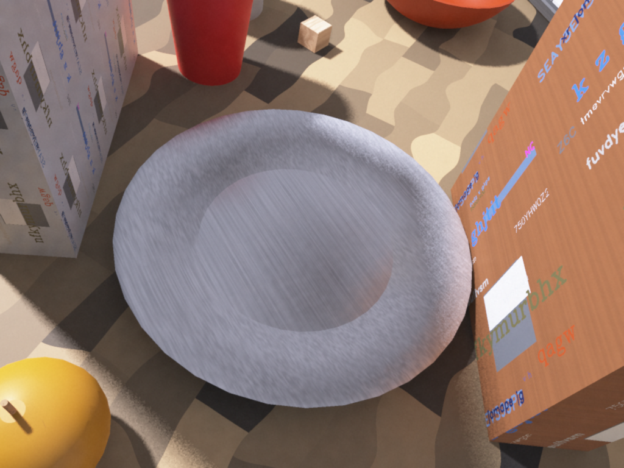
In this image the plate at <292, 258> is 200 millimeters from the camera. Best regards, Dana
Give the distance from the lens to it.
200 millimeters
